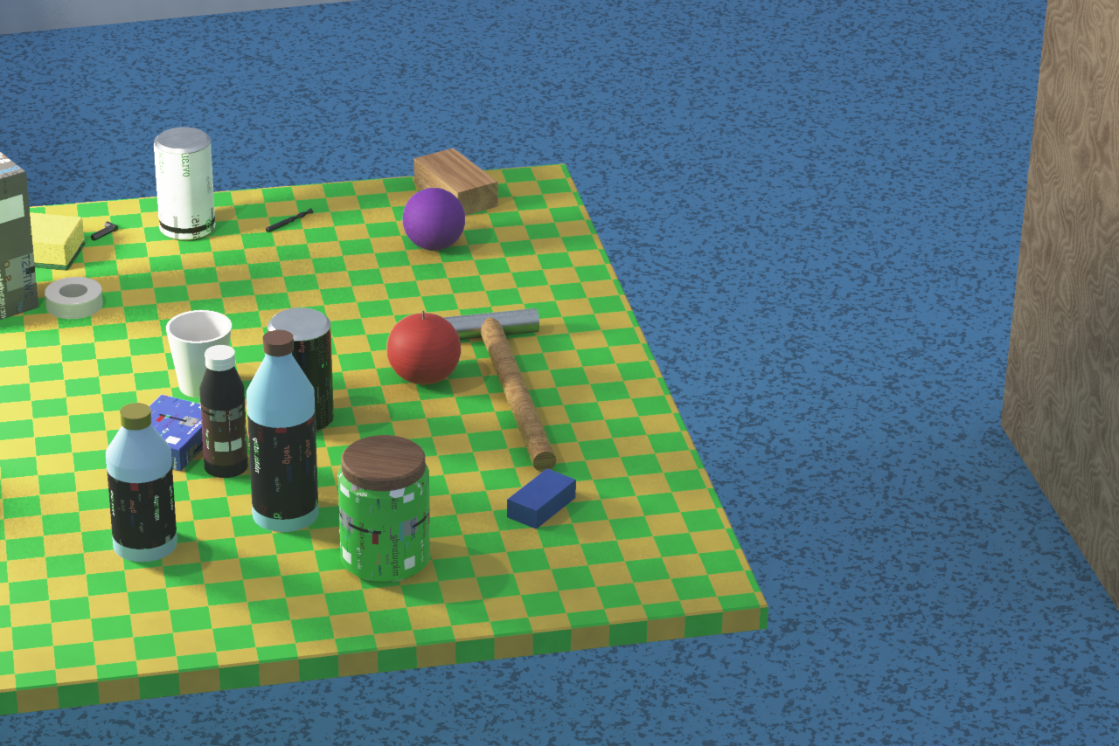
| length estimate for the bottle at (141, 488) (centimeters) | 16 |
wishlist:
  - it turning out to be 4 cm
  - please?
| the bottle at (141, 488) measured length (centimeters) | 16 |
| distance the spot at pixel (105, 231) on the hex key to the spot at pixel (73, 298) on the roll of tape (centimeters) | 19 |
